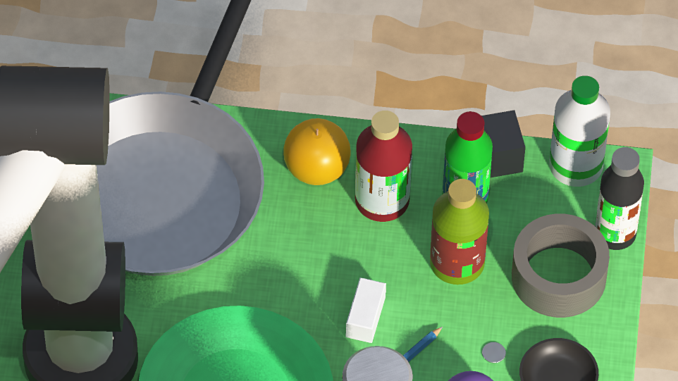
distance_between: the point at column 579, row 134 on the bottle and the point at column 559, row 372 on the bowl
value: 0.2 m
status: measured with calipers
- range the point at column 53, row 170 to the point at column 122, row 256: 0.26 m.
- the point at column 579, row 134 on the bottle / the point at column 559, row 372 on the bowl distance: 0.2 m.
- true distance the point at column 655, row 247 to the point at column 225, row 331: 0.86 m.
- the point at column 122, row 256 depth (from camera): 2.85 m.
